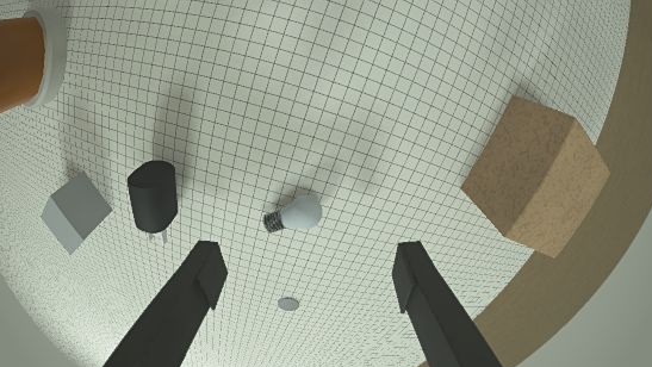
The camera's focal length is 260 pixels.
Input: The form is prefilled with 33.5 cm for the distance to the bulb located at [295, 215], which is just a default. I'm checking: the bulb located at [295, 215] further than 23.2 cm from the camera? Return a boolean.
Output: false
